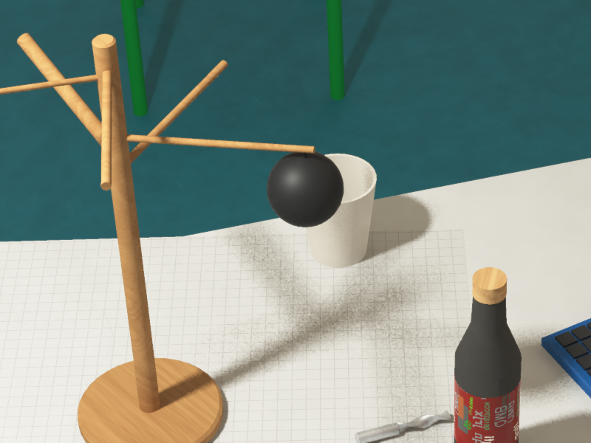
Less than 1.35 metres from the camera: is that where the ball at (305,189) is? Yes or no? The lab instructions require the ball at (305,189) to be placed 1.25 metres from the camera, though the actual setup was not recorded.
No.
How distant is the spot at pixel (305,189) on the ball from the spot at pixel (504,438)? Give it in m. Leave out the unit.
0.32
